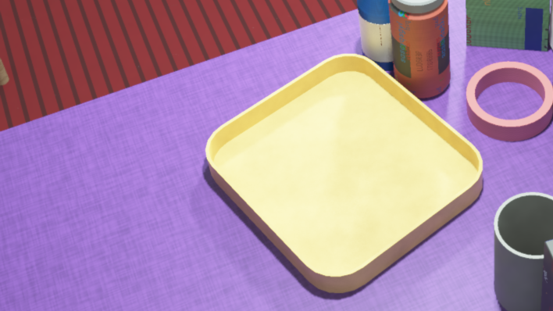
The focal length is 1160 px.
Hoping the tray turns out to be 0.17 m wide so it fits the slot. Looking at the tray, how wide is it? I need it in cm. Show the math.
Depth ≈ 119.4 cm
Endpoints: (261, 229), (425, 105)
Size in pixels = √((425 − 261)² + (229 − 105)²) = 206 px
Actual size = depth × size in pixels ÷ focal length = 119.4 × 206 ÷ 1160 = 21.2 cm
